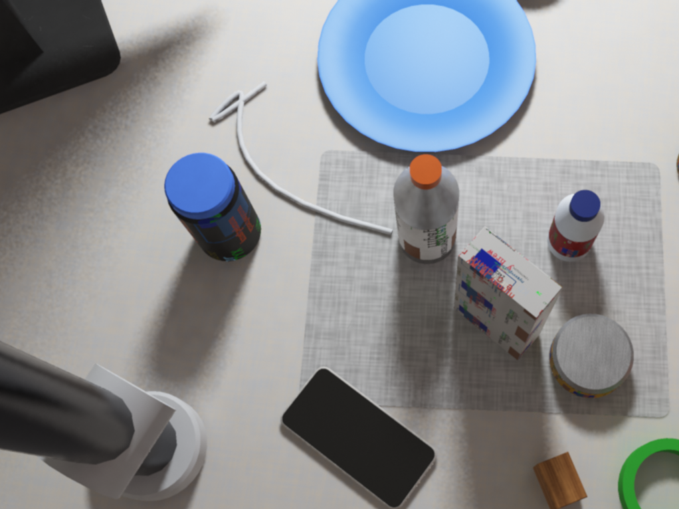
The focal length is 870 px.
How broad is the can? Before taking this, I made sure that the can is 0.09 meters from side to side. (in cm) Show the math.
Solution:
Physical span = 9.0 cm (as stated)
No estimate is needed, so the answer is 9.0 cm.
